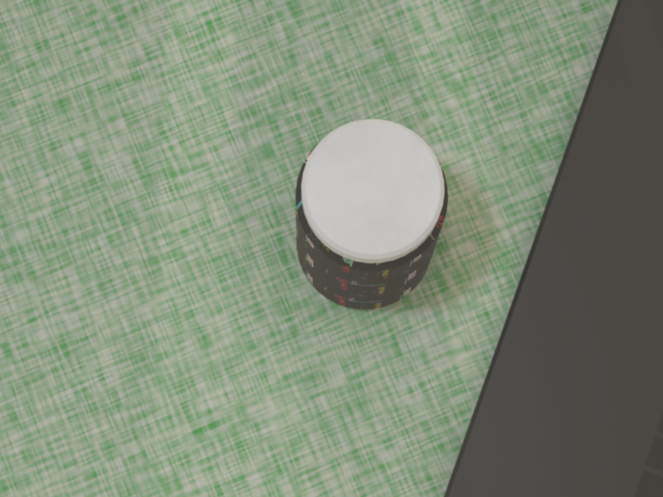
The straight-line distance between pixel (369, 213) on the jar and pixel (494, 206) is 17.2 centimeters.
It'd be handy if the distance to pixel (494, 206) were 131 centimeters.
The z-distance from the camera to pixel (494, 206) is 120.3 centimeters.
